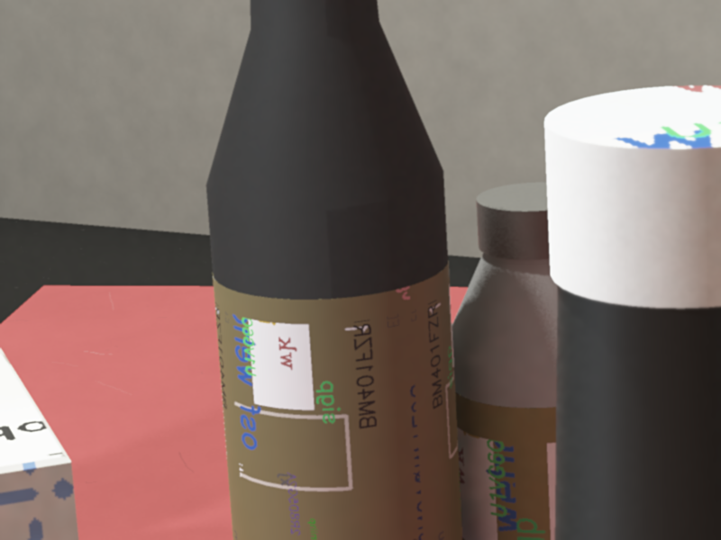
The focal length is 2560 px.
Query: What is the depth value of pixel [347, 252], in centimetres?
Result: around 62 cm
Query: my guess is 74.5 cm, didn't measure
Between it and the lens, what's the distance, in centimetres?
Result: around 62 cm
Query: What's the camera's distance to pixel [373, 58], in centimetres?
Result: around 62.5 cm
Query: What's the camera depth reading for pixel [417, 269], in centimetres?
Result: around 63.1 cm
